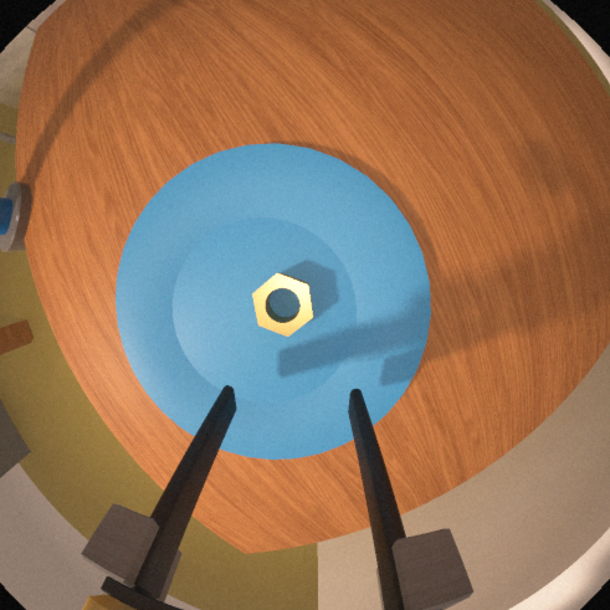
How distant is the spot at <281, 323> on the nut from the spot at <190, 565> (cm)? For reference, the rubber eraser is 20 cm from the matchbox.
278 cm
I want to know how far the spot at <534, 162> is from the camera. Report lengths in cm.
13.6 cm
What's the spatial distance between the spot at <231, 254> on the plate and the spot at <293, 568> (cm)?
220.4 cm
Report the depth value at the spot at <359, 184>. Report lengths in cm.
13.6 cm
